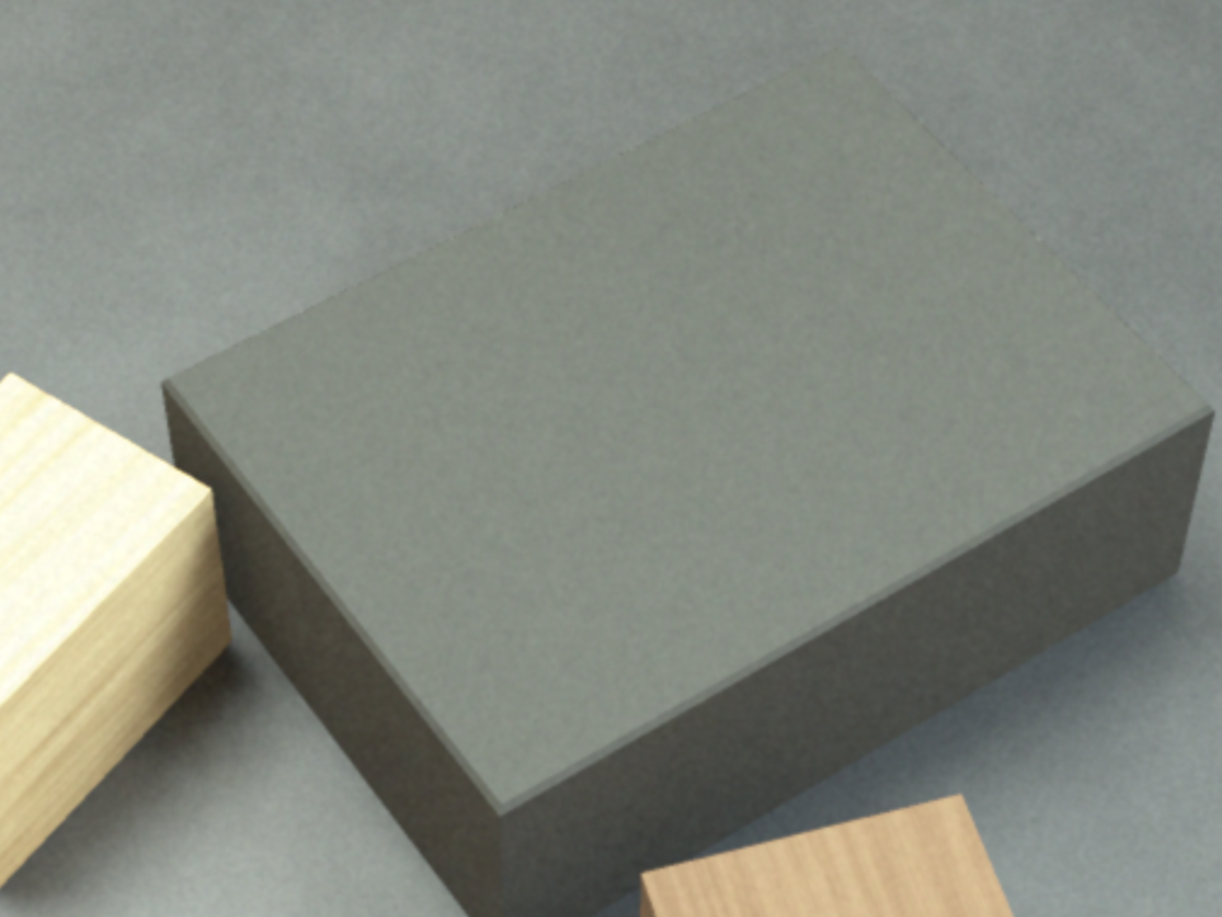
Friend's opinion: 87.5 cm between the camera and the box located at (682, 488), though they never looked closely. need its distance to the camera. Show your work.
True size ~ 11.4 cm
Edges: (301, 692), (1053, 252)
Size in pixels = sqrt((1053 - 301)**2 + (692 - 252)**2) = 871 px
Focal length ~ 3370 px
Depth = focal length * true size / size in pixels = 3370 * 11.4 / 871 = 44.1 cm
